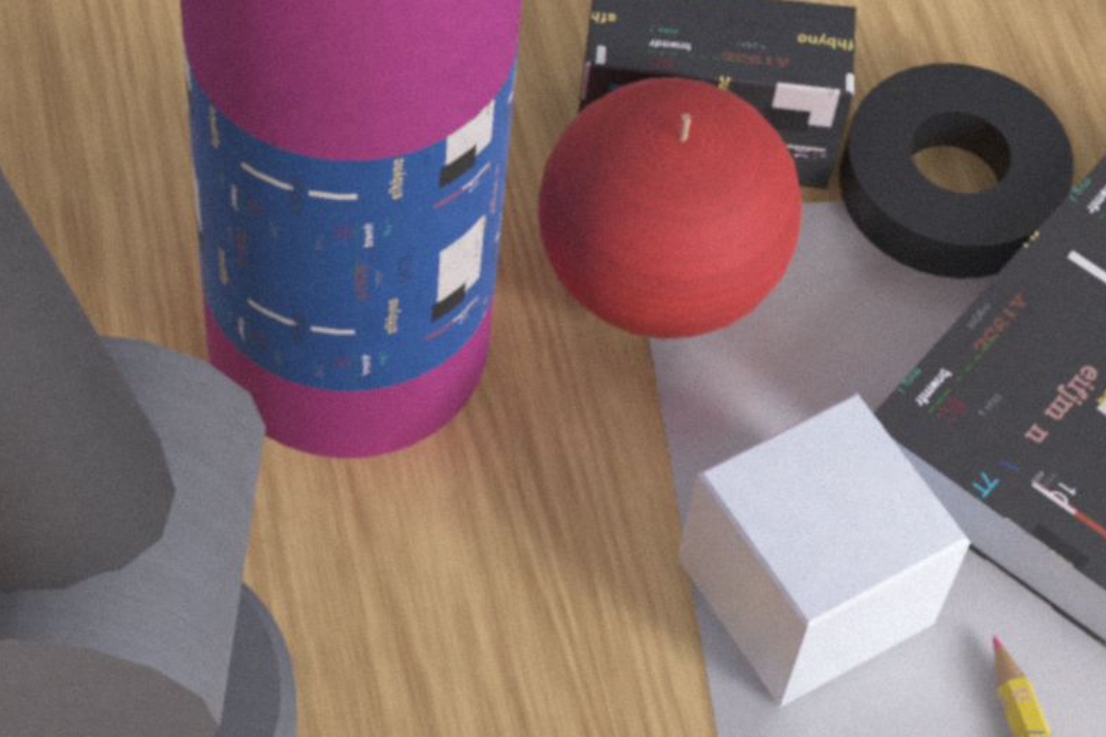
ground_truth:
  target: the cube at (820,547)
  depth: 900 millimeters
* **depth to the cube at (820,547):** 900 millimeters.
